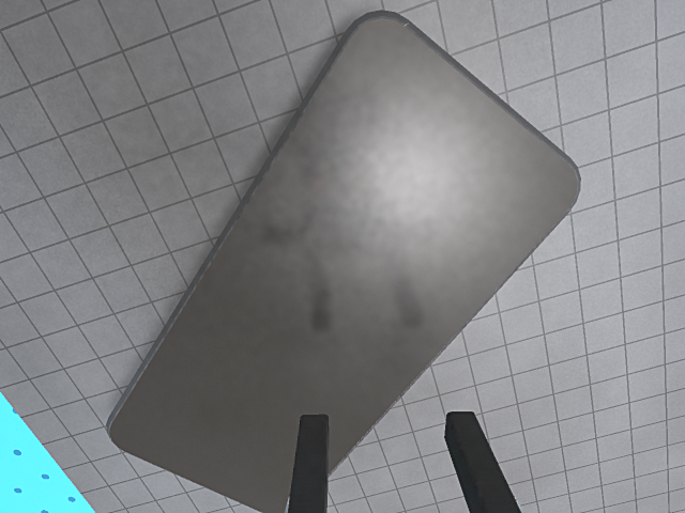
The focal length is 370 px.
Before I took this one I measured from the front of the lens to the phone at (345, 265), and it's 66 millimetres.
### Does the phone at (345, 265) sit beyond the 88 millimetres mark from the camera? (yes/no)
no

